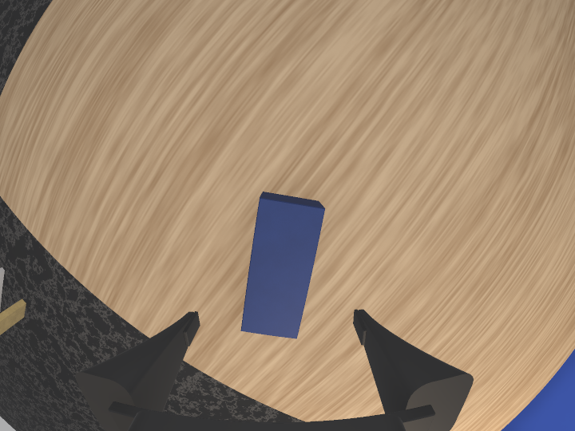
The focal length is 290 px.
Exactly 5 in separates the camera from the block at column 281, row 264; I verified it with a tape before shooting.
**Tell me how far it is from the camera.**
5 in, as you mentioned.

